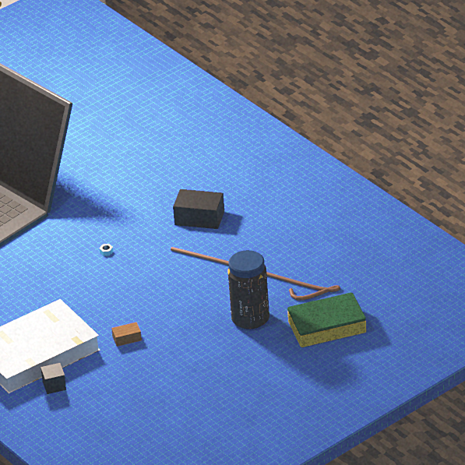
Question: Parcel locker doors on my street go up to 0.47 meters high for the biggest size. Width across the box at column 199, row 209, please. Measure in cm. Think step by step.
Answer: Distance from the camera ≈ 530.8 cm
Edges: (173, 206), (223, 211)
Size in pixels = √((223 − 173)² + (211 − 206)²) = 50 px
Focal length ≈ 3180 px
Real size = distance from the camera × size in pixels / focal length = 530.8 × 50 / 3180 = 8.3 cm
